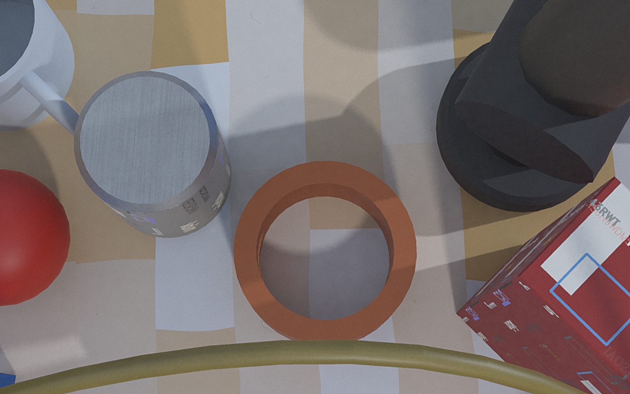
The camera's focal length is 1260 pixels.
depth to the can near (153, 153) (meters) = 0.64
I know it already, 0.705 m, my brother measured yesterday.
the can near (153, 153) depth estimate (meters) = 0.705
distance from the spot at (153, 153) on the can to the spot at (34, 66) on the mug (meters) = 0.103
